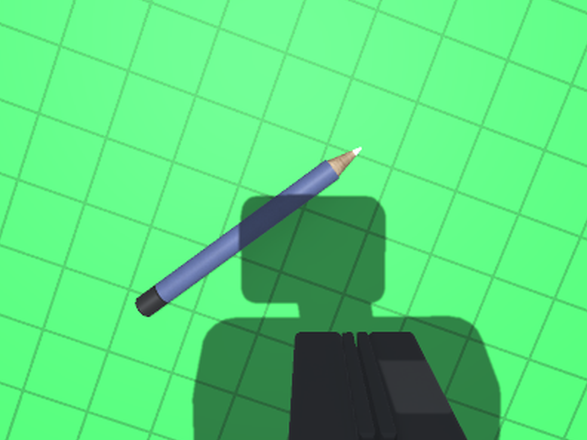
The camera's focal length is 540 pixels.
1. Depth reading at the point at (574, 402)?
26 cm or so.
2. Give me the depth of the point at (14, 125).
The depth is 23.6 cm.
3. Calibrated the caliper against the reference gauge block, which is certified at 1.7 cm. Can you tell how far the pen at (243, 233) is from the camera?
23.5 cm, roughly.
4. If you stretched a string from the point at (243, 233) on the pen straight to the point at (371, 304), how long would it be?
6.8 cm
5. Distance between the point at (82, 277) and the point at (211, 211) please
~6.6 cm
